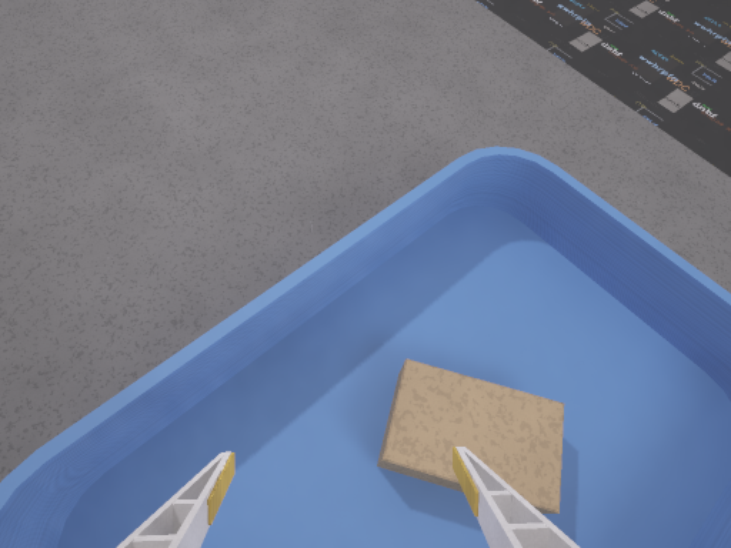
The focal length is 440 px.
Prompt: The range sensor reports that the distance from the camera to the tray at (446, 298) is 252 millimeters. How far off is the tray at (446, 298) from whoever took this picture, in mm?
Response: 252

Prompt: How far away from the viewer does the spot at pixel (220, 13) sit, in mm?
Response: 374

